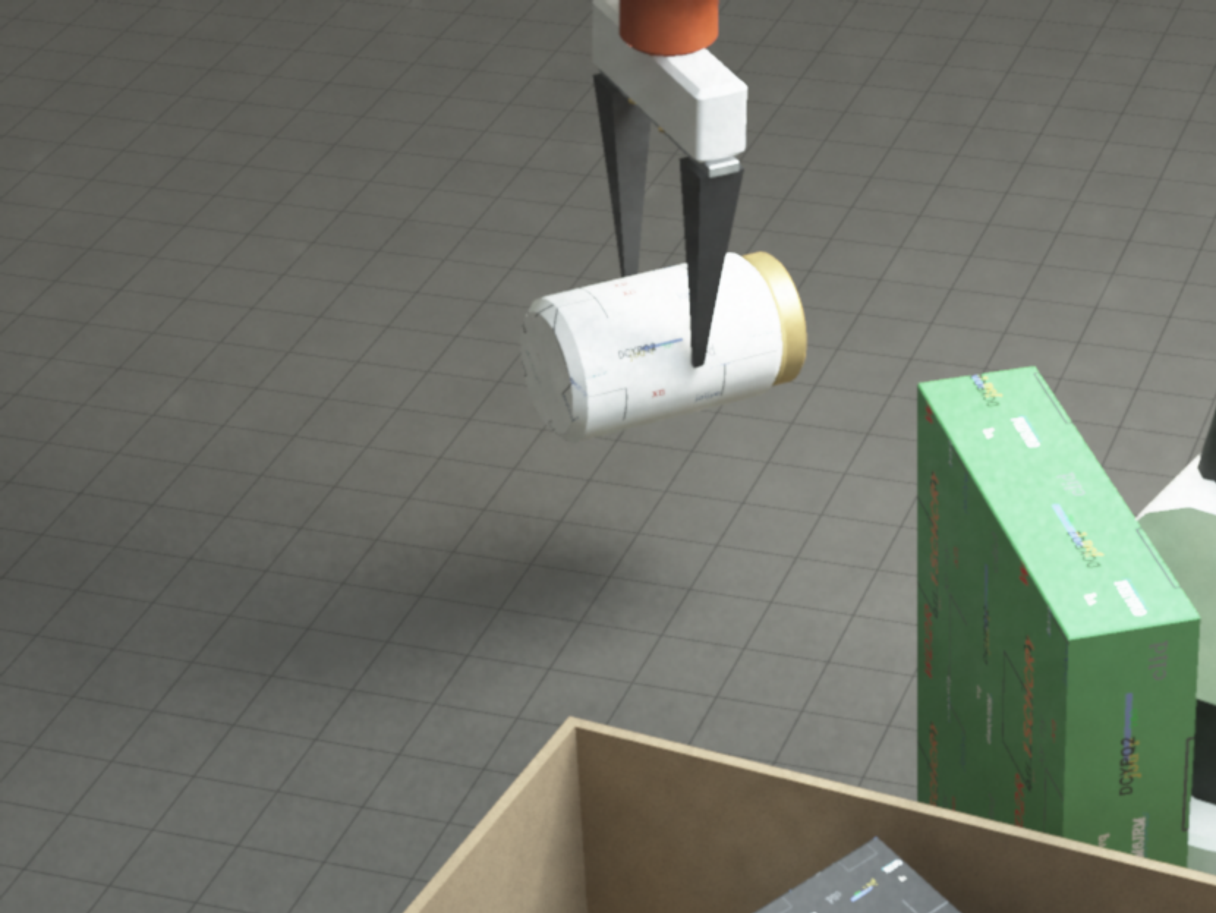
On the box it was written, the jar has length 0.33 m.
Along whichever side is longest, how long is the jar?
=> 0.33 m
